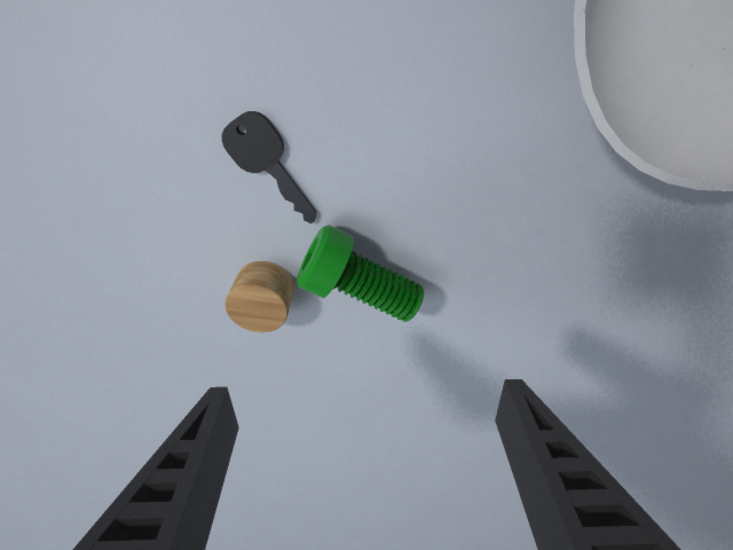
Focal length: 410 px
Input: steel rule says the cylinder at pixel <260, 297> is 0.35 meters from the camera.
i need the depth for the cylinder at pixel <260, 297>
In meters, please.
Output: 0.35 meters.
